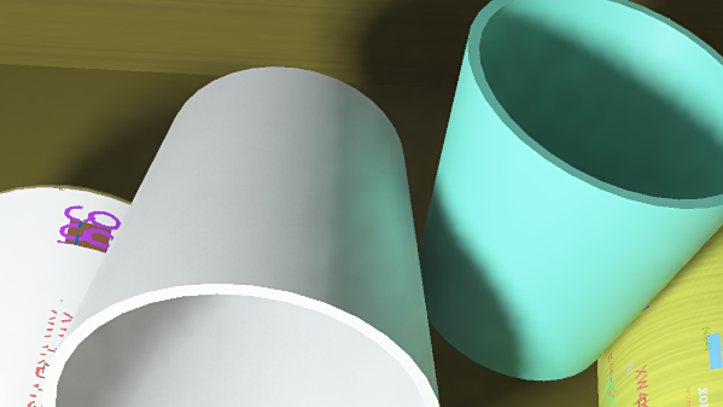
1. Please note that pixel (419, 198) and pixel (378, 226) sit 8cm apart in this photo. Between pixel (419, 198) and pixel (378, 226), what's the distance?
8cm
